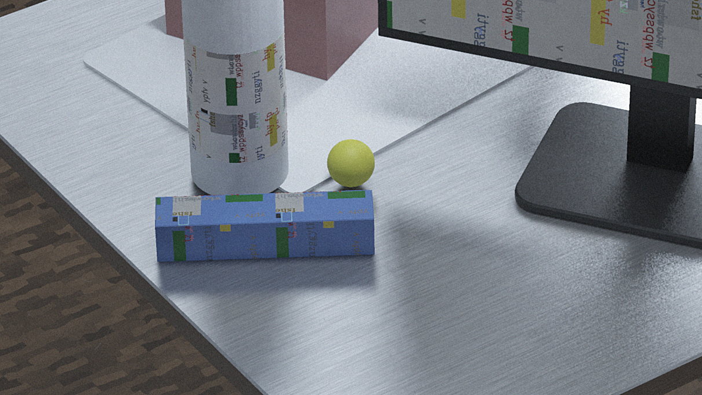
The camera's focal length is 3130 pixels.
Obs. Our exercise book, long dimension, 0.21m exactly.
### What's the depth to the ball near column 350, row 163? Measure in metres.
2.76m

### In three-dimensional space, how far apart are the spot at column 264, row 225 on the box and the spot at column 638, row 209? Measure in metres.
0.33m

